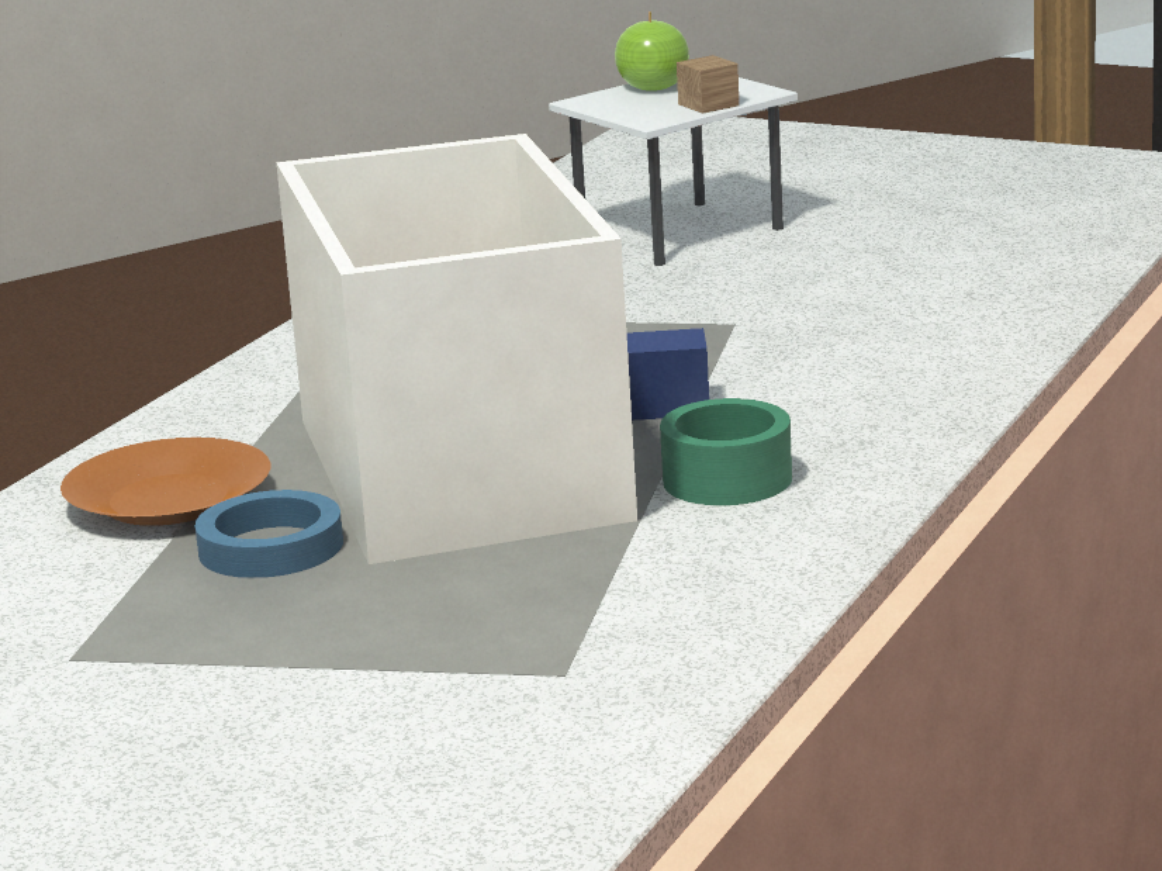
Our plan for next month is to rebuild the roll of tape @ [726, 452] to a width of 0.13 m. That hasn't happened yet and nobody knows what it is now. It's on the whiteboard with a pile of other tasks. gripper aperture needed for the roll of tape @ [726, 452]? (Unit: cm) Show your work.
Depth: about 212.1 cm
Edge pixels: (661, 451), (791, 451)
Span in the image = 791 - 661 = 130 px
Focal length: about 2810 px
Actual span = depth * span in the image / focal length = 212.1 * 130 / 2810 = 9.8 cm
